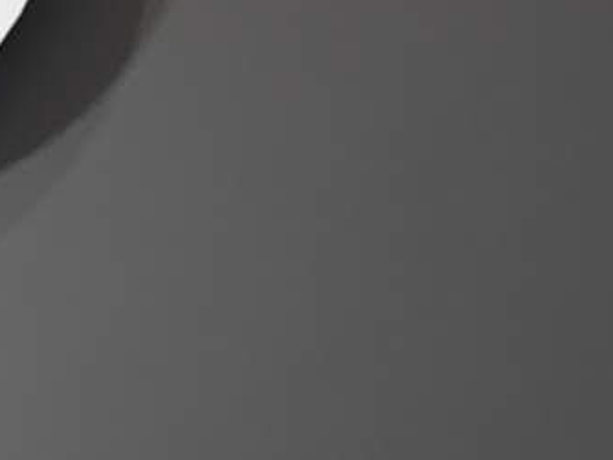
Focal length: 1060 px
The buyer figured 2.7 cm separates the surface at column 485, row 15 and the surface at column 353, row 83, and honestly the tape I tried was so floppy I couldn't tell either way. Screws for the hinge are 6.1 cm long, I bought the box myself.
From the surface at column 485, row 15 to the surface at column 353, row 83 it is 3.3 cm.
